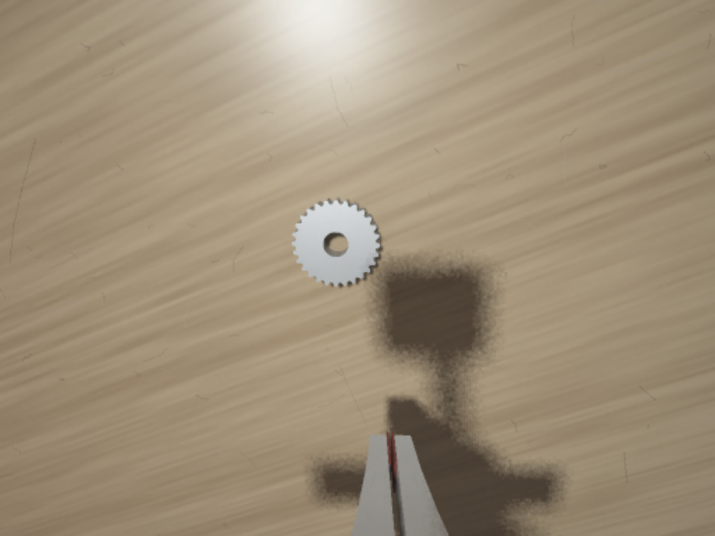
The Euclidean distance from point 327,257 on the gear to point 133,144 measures 0.1 m.
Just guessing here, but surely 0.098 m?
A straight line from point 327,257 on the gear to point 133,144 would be 0.1 m long.
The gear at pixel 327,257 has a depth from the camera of 0.169 m.
